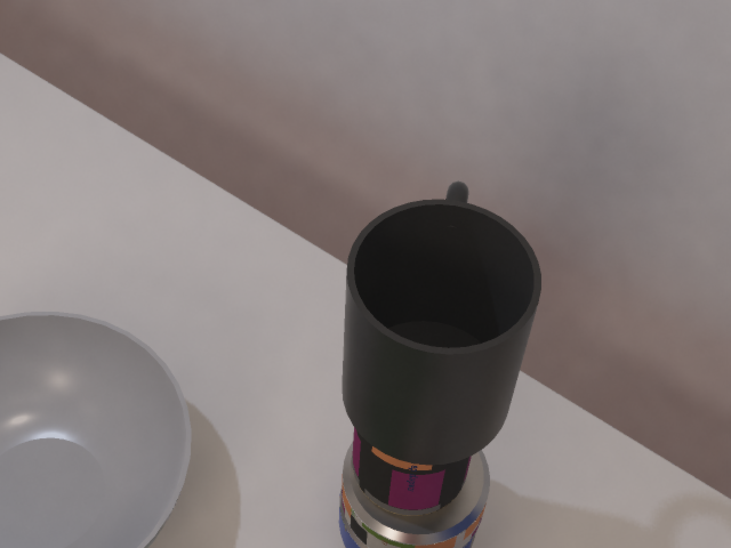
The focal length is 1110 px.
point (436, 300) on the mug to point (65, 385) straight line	300 millimetres
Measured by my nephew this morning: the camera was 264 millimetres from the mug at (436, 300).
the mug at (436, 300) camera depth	264 millimetres
